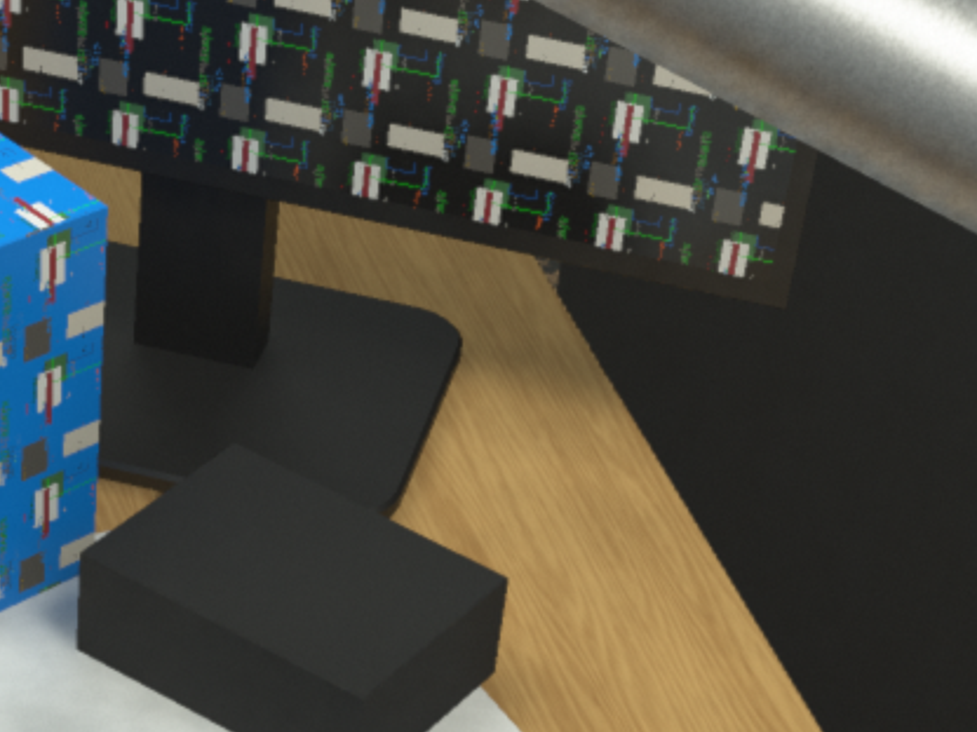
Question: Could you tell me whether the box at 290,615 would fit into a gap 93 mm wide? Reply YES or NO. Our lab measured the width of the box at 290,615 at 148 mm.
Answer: NO

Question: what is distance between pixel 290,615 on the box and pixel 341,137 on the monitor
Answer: 224 mm

